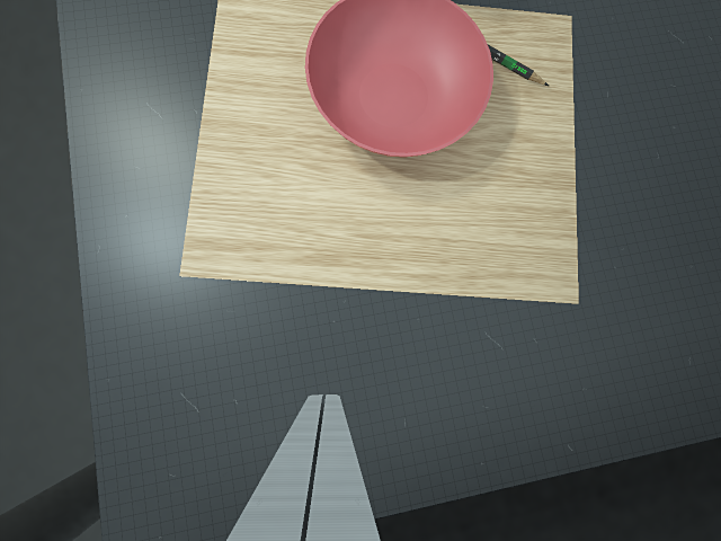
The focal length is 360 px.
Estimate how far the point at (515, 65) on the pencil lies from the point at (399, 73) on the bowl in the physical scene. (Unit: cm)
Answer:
Roughly 12.5 cm.
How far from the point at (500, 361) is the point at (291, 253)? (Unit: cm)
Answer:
That's roughly 22.9 cm.
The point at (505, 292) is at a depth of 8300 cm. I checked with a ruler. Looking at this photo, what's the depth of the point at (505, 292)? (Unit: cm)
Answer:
It looks closer to 35.7 cm, so I'd double-check that 8300 cm.
